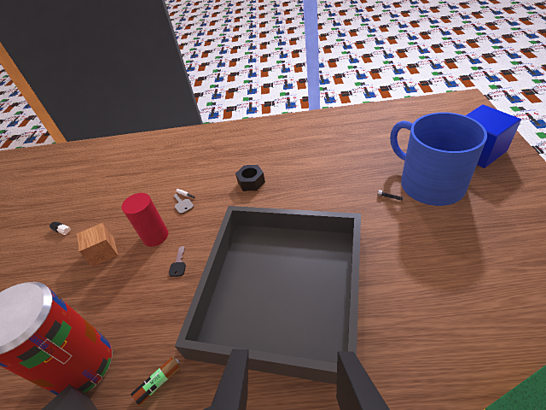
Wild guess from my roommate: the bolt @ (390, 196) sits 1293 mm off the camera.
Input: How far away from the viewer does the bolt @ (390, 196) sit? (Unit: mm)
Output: 484 mm.
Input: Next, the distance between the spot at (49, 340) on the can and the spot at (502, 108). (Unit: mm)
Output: 2023 mm.
